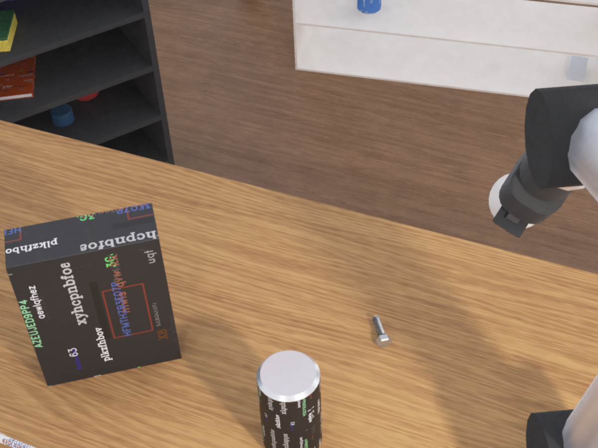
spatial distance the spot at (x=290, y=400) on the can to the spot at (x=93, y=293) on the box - 10 in
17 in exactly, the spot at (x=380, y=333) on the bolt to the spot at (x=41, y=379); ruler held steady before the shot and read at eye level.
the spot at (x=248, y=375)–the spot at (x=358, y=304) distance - 7 in
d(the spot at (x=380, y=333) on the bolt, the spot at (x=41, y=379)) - 17 in
